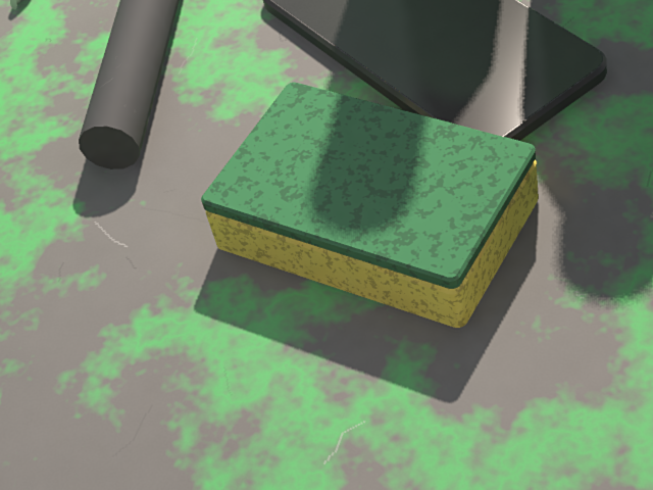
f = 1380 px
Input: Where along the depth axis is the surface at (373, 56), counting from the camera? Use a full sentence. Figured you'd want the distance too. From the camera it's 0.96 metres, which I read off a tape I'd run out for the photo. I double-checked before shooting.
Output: The surface at (373, 56) sits 0.96 metres from the camera.
